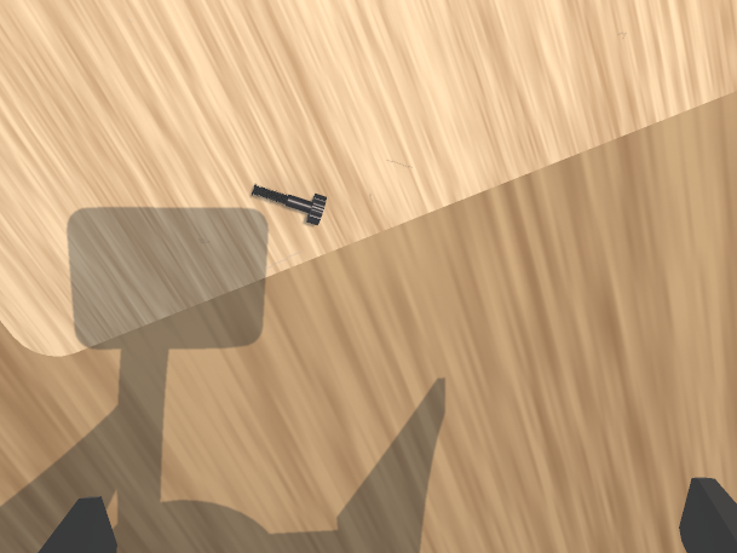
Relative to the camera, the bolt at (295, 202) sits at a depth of 201 mm.
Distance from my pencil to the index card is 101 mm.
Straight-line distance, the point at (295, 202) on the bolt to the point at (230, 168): 23 mm.
